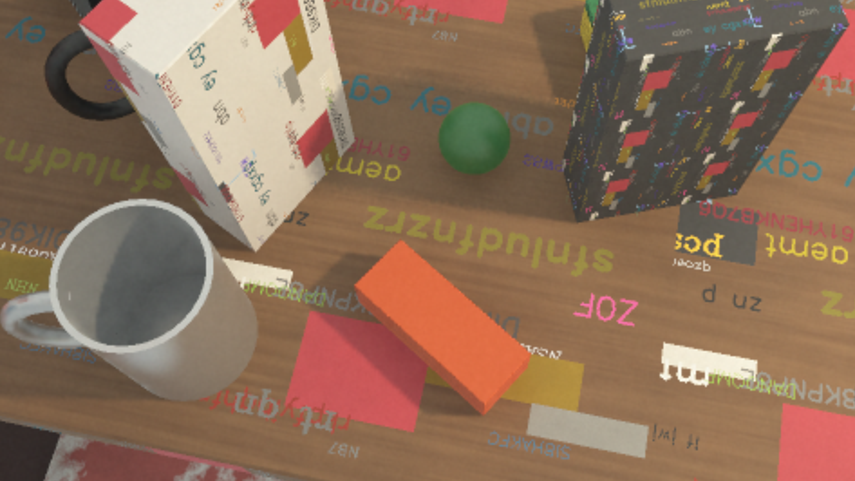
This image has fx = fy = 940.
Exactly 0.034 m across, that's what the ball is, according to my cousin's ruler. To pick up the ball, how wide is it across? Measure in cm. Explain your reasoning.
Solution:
Real size ~ 3.4 cm (given)
Answer: 3.4 cm
